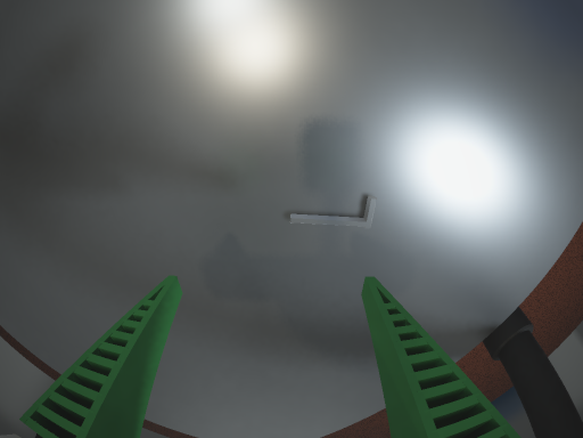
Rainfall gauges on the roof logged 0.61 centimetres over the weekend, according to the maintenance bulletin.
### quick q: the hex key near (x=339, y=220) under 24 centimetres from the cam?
yes

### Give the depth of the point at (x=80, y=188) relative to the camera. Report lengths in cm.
approximately 17 centimetres

